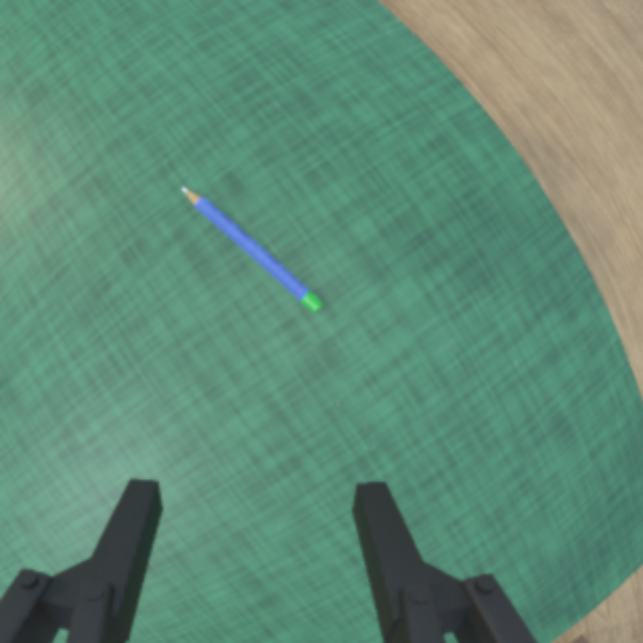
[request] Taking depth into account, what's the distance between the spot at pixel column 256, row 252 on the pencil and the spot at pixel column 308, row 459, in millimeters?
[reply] Around 125 mm.
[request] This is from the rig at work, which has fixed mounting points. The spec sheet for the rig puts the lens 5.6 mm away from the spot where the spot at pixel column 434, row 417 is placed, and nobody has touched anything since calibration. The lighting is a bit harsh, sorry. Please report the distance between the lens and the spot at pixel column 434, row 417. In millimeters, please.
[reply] I think there's been a mix-up: it looks like 241 mm, not 5.6 mm.
